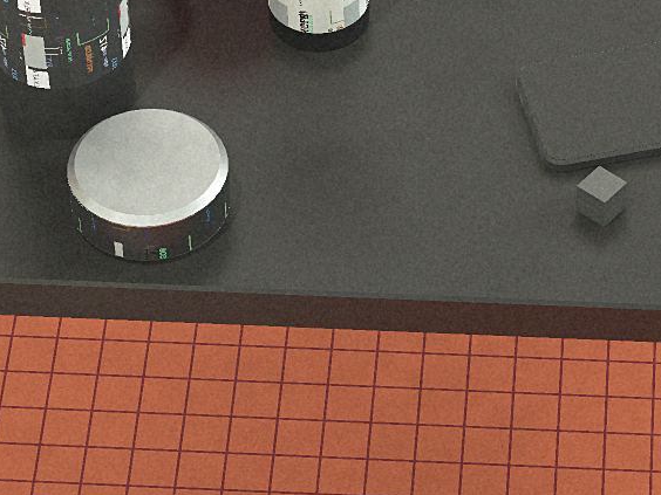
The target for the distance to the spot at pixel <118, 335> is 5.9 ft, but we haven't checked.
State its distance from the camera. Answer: 9.4 ft
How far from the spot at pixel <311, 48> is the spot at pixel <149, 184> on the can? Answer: 0.5 ft
